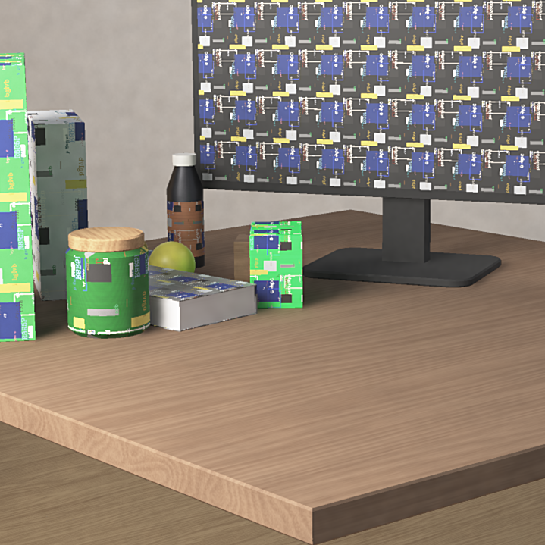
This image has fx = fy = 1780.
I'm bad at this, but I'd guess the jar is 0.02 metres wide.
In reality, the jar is 0.09 metres wide.
